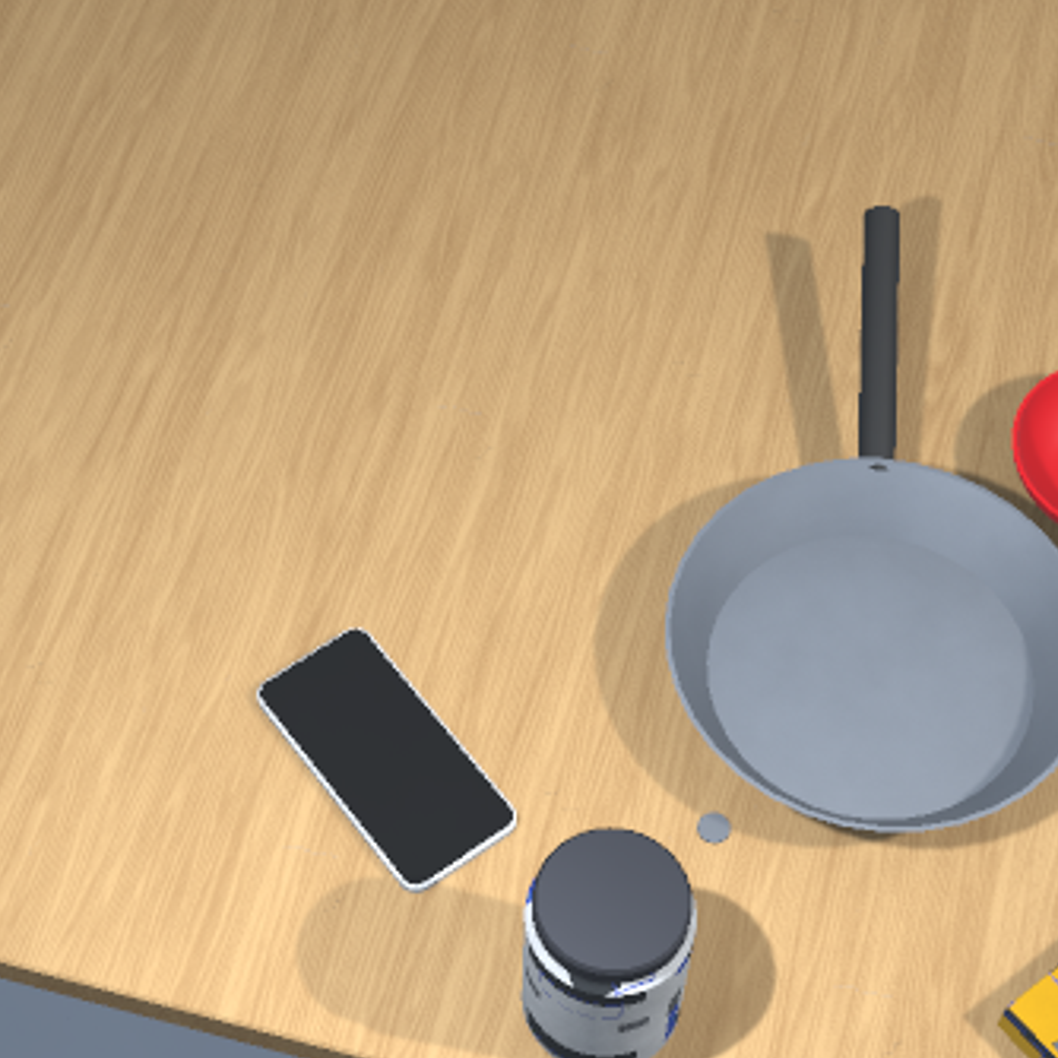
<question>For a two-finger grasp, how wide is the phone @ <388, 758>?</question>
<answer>7.6 cm</answer>
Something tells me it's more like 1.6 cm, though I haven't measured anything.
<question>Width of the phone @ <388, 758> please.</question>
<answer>7.6 cm</answer>
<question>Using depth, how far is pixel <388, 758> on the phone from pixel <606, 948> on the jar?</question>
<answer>23.7 cm</answer>
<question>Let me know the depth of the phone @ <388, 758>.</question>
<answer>130.7 cm</answer>
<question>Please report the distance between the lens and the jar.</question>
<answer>111.5 cm</answer>
